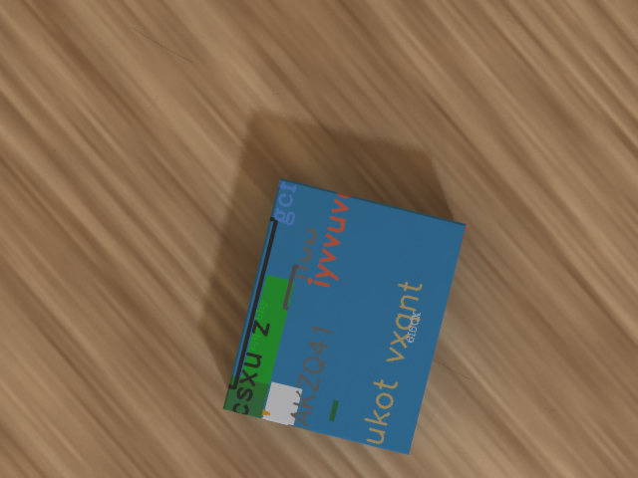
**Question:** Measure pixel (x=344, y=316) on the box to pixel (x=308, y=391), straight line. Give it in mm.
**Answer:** About 30 mm.

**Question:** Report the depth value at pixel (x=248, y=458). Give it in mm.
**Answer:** About 337 mm.

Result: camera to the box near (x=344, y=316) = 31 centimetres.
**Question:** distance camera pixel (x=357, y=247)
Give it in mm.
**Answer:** About 310 mm.

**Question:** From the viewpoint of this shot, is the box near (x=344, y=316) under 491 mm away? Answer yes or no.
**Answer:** Yes.

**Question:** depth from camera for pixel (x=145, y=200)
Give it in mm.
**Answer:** About 336 mm.

